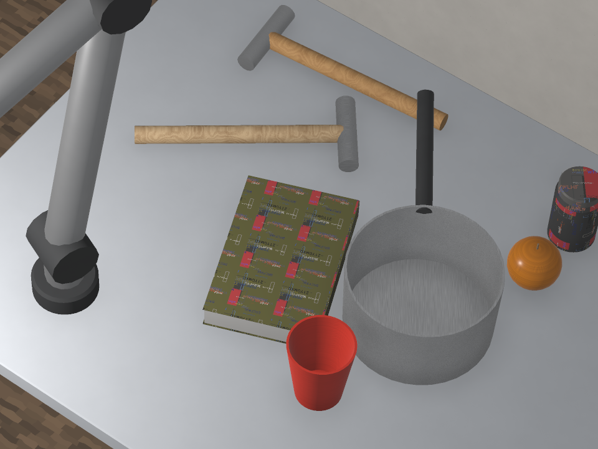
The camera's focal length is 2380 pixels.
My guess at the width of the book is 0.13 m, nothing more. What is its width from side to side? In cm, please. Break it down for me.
Depth ~ 305.8 cm
Edges: (224, 245), (338, 279)
Size in pixels = sqrt((338 - 224)**2 + (279 - 245)**2) = 119 px
True size = depth * size in pixels / focal length = 305.8 * 119 / 2380 = 15.3 cm
